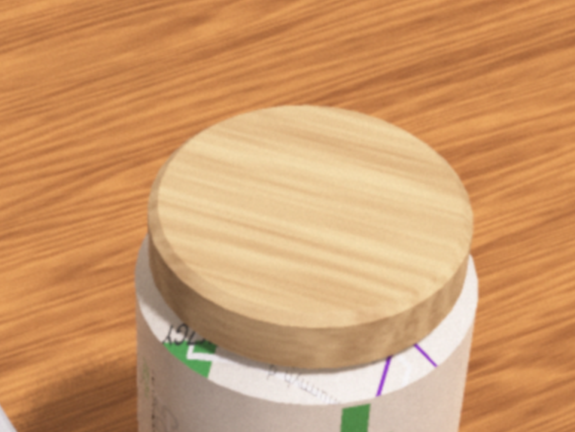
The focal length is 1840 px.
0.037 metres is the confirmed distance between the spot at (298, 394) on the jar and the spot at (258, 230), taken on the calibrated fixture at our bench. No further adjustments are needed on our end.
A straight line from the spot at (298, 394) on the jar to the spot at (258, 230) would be 0.037 metres long.
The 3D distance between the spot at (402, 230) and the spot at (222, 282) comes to 0.043 metres.
